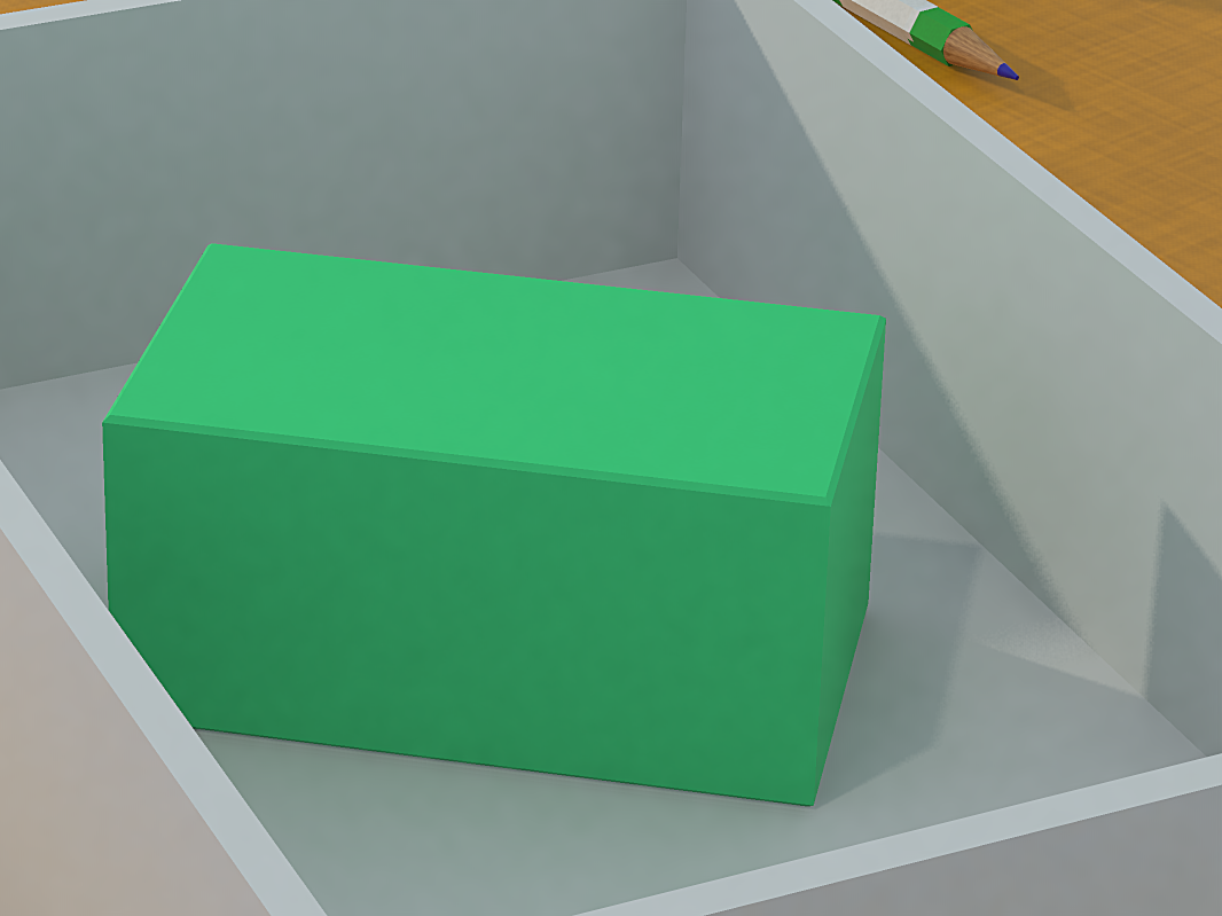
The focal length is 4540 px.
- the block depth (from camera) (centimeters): 70.8
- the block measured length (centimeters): 13
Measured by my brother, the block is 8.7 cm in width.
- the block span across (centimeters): 8.7
